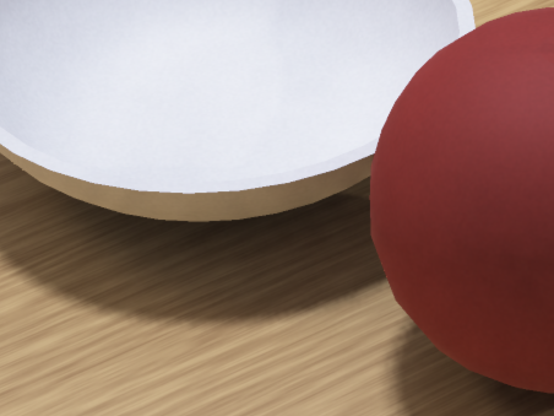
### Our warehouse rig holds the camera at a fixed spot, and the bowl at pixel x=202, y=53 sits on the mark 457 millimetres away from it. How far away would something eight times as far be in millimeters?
3656 millimetres

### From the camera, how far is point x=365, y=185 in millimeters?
Approximately 430 millimetres

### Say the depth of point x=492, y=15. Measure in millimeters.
Approximately 469 millimetres

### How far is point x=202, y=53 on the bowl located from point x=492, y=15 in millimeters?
Approximately 55 millimetres

